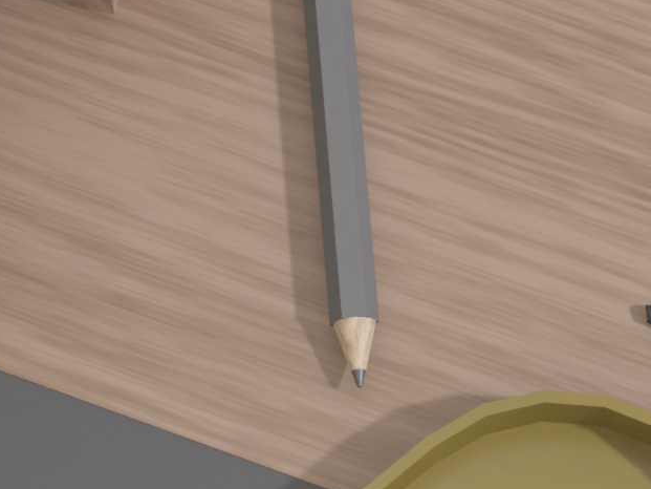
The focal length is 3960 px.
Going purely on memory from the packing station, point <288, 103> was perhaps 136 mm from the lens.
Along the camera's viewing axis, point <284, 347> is 735 mm out.
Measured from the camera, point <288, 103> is 751 mm away.
